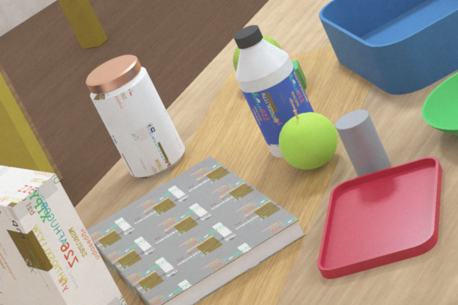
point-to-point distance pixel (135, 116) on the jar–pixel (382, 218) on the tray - 0.4 m
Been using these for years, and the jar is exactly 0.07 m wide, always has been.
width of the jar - 0.07 m
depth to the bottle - 1.59 m
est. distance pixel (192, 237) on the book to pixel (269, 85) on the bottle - 0.19 m
